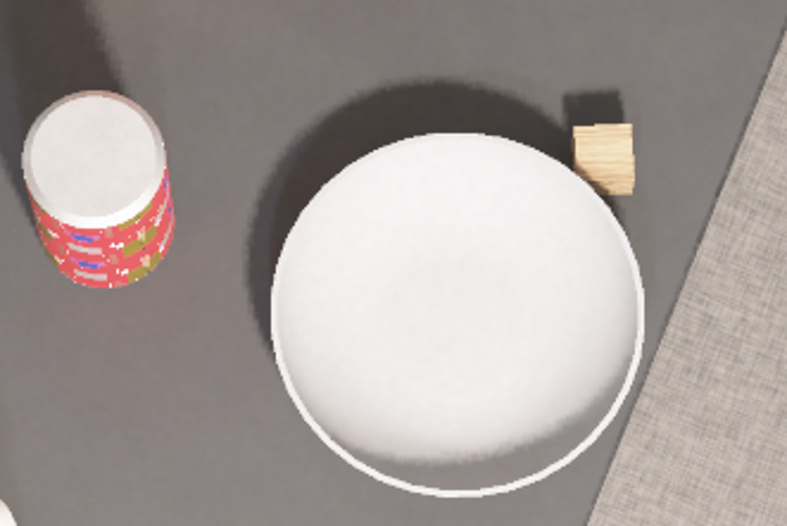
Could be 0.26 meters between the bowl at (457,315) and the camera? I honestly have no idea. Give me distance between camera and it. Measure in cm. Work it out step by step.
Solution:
Actual span: about 17.6 cm
Endpoints: (272, 315), (643, 315)
Apparent span = 643 - 272 = 371 px
Focal length: about 5030 px
Depth = focal length * actual span / apparent span = 5030 * 17.6 / 371 = 238.6 cm
